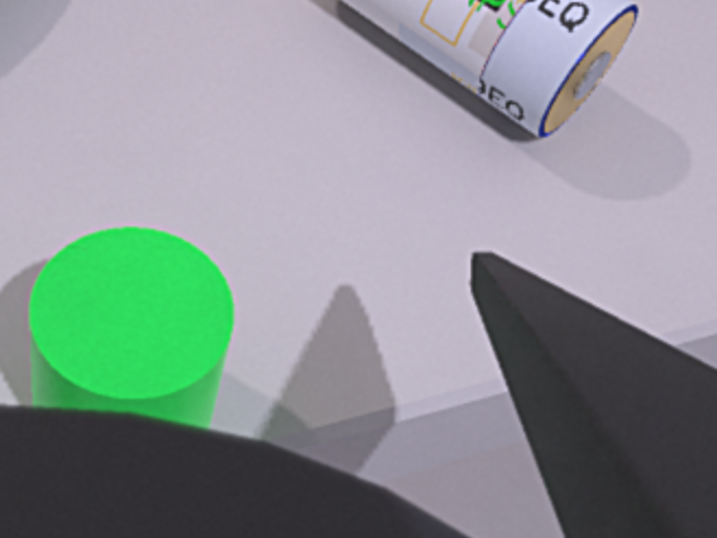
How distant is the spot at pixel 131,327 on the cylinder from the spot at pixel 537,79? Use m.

Approximately 0.102 m

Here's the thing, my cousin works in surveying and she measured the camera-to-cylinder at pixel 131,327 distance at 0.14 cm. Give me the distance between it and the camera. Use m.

That 0.14 cm doesn't fit this picture. I'd estimate 0.14 m.

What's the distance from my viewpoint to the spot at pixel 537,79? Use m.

Approximately 0.202 m

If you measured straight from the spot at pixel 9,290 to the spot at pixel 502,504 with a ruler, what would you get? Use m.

Approximately 0.883 m

